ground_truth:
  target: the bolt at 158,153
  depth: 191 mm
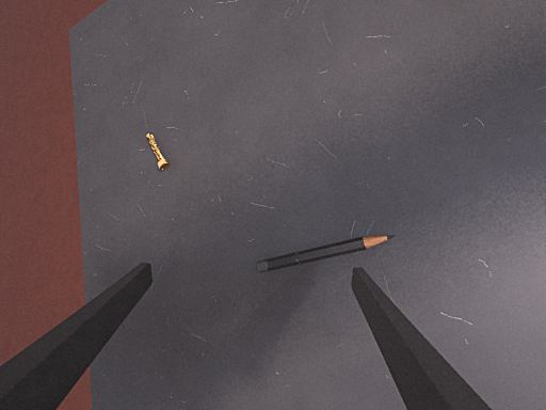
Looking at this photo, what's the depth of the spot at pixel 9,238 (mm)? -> 1173 mm
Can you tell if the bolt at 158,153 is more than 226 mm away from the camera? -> No
